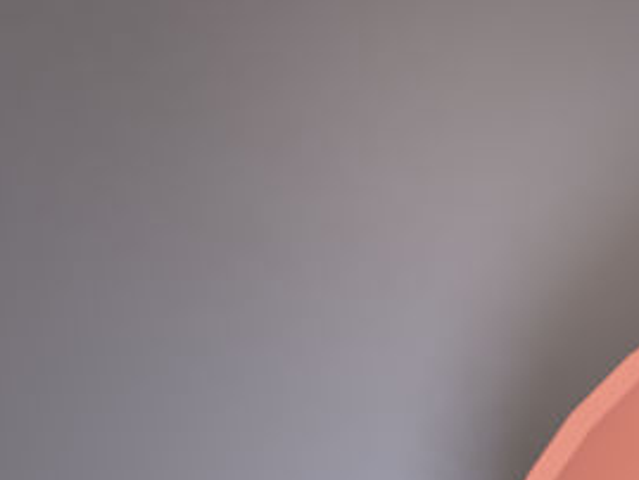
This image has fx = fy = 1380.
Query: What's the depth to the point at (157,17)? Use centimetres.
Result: The camera is 19.7 cm from the point at (157,17).
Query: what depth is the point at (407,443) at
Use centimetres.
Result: Roughly 20.1 cm from the viewpoint.
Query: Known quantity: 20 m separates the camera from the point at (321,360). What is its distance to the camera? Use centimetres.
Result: I think there's been a mix-up: it looks like 20 cm, not 20 m.
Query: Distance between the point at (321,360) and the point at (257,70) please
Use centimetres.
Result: 4.3 cm
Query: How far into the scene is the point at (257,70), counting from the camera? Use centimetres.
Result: Estimated at 19.6 cm.
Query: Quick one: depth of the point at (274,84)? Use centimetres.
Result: Its depth is about 19.6 cm.
